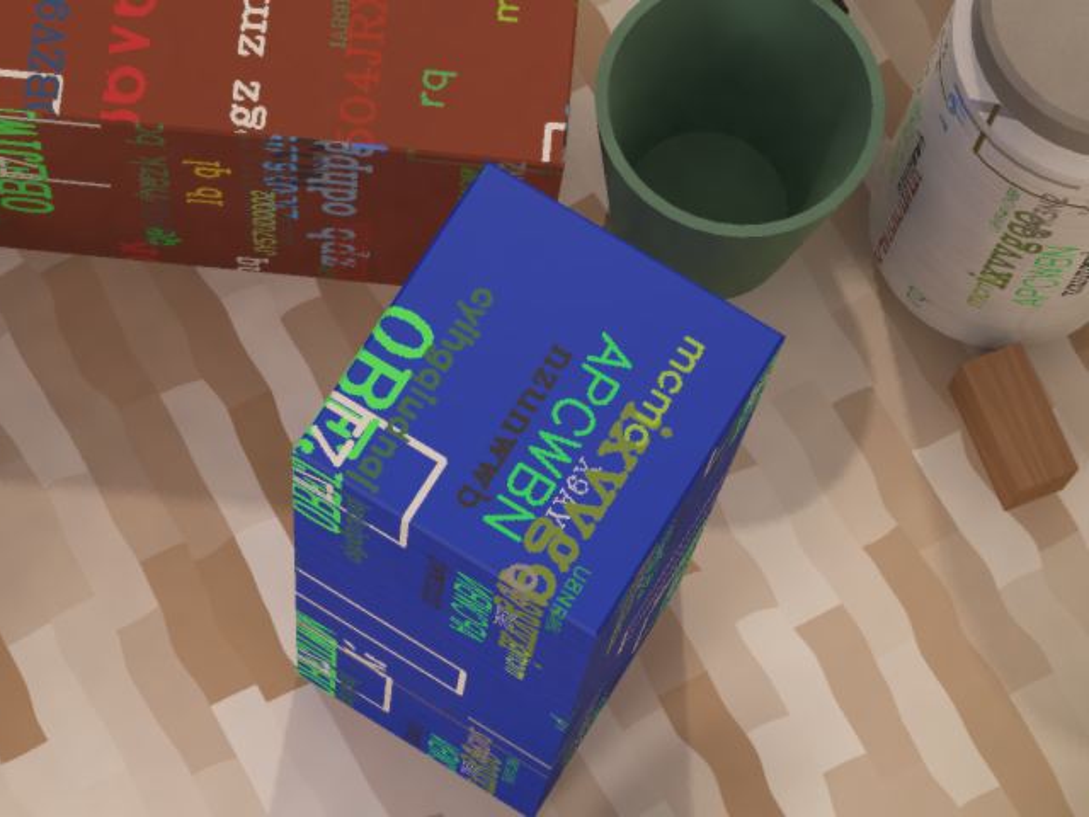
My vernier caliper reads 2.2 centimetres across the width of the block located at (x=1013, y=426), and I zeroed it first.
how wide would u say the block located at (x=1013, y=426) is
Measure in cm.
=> 2.2
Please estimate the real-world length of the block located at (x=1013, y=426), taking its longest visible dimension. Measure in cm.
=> 3.9
